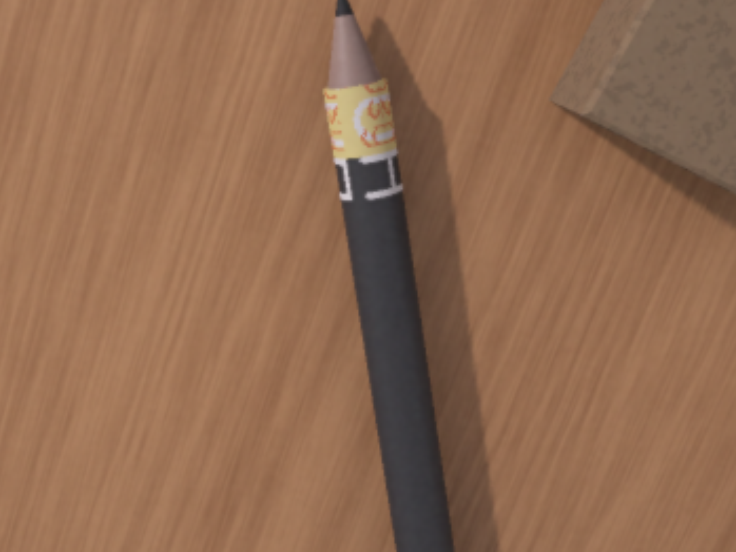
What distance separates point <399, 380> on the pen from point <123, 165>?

They're about 5.9 centimeters apart.

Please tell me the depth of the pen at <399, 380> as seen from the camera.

It's about 18.1 centimeters away.

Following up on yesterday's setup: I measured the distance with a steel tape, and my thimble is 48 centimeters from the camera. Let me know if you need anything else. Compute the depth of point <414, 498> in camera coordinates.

Depth: 18.7 centimeters.

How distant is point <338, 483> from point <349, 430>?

About 1 centimeter apart.

